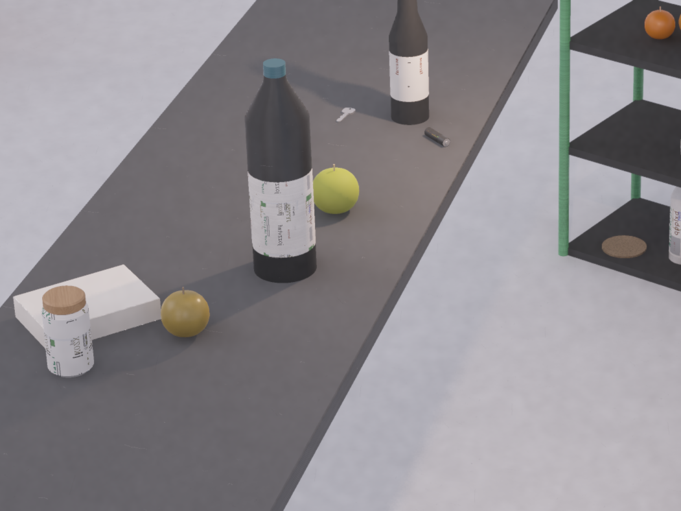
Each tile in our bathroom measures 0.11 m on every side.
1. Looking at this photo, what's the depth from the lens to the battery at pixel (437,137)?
Approx. 3.69 m.
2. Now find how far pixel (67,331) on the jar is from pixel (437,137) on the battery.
Approx. 0.83 m.
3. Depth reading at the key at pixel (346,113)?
Approx. 3.79 m.
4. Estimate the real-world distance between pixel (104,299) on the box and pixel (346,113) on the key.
Approx. 0.71 m.
